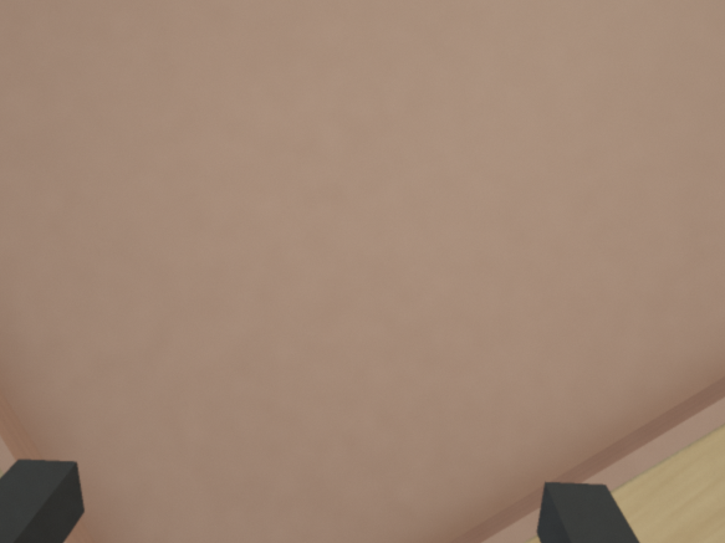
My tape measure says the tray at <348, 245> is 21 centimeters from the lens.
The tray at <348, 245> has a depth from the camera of 21 centimeters.
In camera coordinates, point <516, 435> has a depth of 21 centimeters.
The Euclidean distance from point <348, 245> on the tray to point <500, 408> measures 8 centimeters.
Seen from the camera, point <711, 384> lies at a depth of 20 centimeters.
